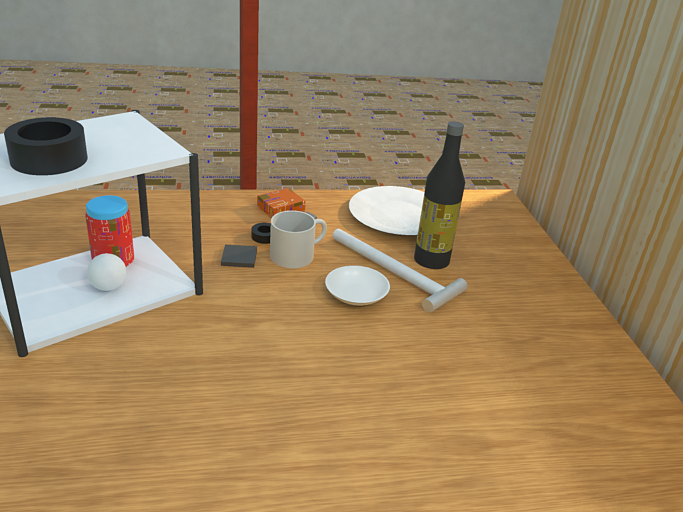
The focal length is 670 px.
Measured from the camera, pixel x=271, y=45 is 458 cm away.
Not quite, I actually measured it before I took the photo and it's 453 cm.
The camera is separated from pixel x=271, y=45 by 453 cm.
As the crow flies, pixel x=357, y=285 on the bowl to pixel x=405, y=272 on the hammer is 10 cm.
